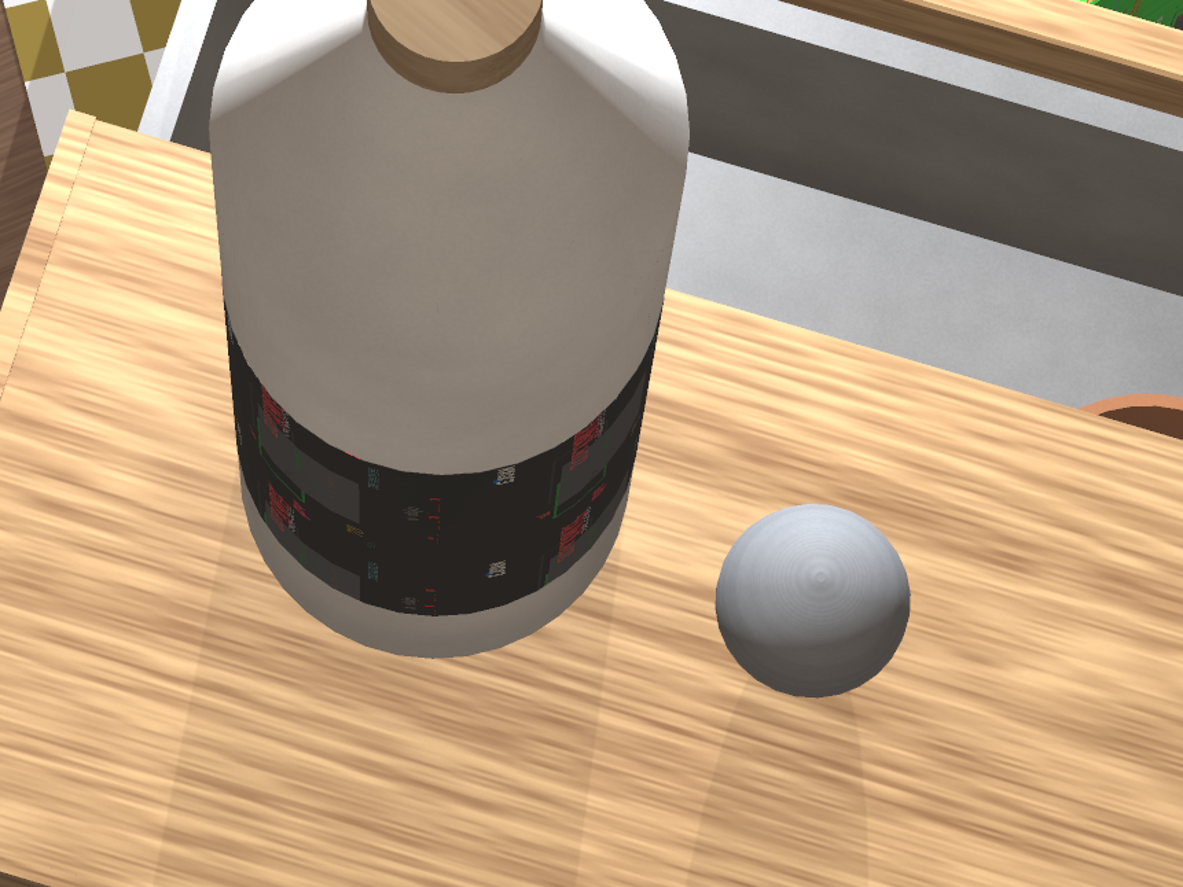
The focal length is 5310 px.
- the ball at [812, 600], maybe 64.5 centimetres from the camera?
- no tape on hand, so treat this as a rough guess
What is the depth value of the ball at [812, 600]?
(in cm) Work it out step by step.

Actual span ≈ 4.2 cm
Edge pixels: (725, 557), (899, 643)
Span in the image = √((899 - 725)² + (643 - 557)²) = 194 px
Distance = focal length × actual span / span in the image = 5310 × 4.2 / 194 = 115.0 cm
